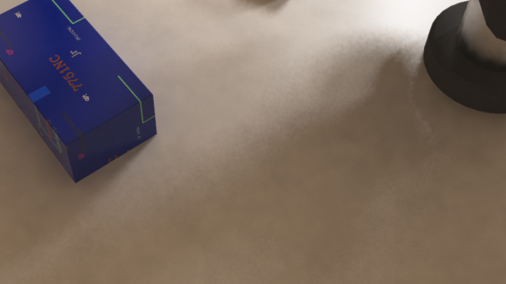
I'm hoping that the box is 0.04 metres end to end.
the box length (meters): 0.18
